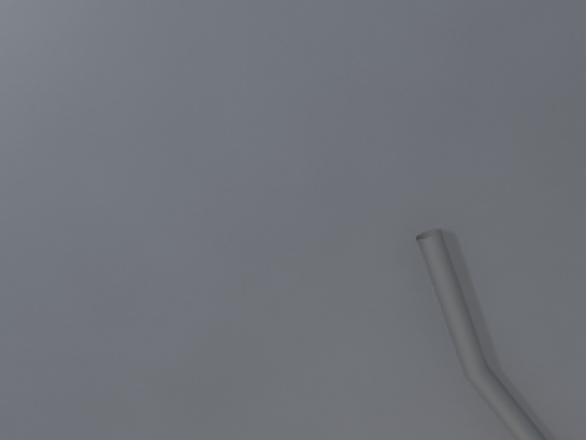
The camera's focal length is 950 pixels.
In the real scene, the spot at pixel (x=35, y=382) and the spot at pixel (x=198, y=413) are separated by 0.034 m, point to point.
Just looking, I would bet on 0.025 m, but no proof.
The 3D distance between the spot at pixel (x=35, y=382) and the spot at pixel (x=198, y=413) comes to 0.034 m.
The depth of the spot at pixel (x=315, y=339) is 0.198 m.
